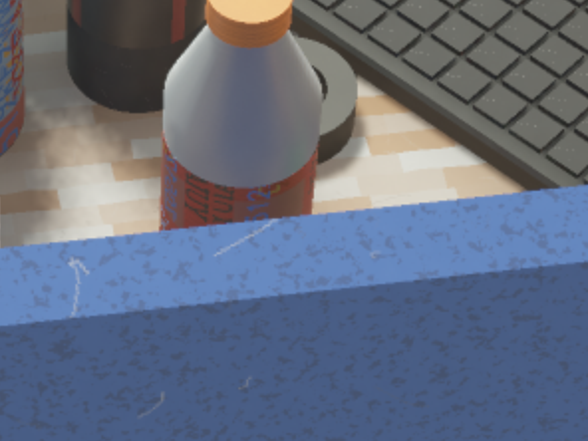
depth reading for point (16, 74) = 45.1 inches
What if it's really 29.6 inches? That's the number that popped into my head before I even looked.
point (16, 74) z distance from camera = 45.1 inches
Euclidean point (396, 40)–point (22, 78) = 6.3 inches
